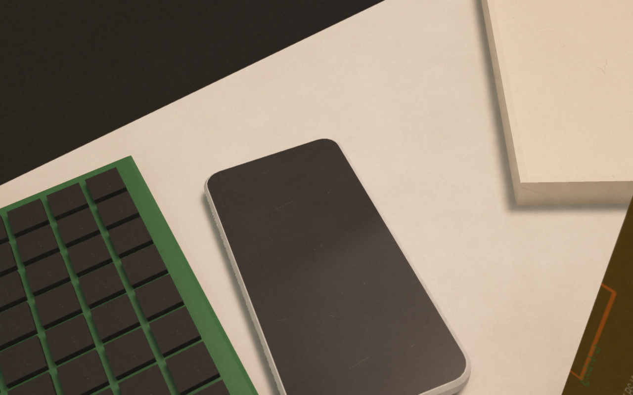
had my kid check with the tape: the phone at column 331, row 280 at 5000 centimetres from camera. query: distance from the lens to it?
About 30 centimetres, going by the photo. Is 5000 centimetres a typo?

